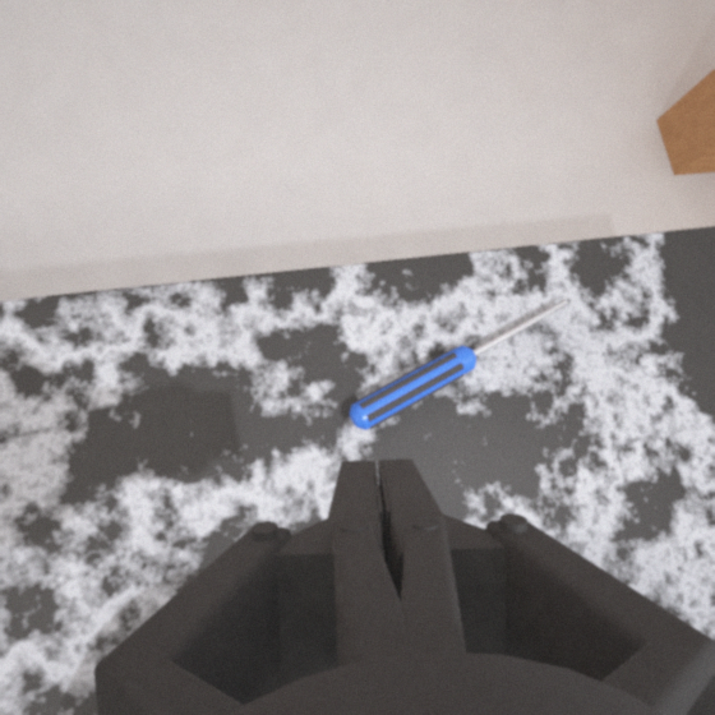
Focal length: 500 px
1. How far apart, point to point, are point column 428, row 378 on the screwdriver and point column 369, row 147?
97.6 cm
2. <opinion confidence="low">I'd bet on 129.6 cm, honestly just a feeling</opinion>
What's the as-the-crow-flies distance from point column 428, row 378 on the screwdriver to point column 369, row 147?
97.6 cm
